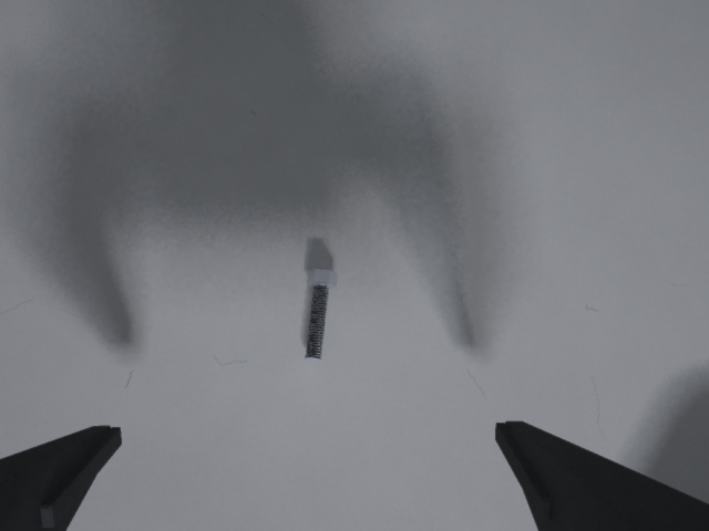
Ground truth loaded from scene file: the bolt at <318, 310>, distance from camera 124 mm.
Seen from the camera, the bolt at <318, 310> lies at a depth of 124 mm.
